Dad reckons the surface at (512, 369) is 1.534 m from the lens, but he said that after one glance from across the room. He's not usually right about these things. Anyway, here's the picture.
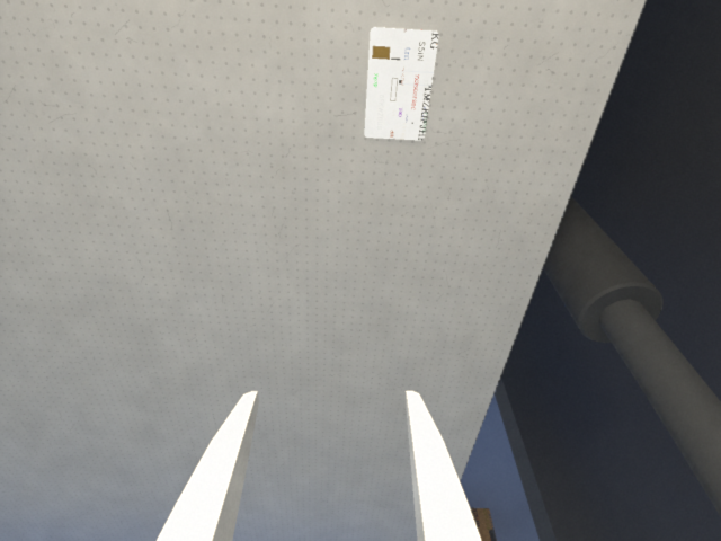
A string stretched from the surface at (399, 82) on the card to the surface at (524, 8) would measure 0.106 m.
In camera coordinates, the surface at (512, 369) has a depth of 1.344 m.
